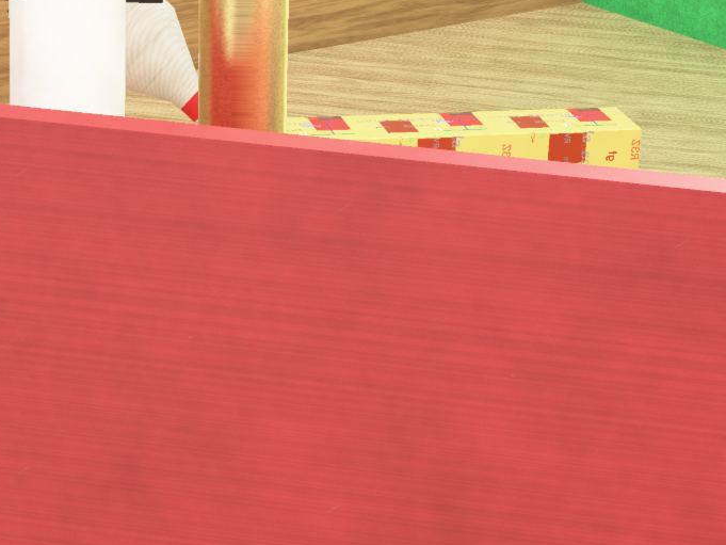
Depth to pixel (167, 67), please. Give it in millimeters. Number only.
2039
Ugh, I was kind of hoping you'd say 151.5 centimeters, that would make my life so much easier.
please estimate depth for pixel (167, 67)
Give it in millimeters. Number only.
2039
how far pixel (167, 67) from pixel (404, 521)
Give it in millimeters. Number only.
906
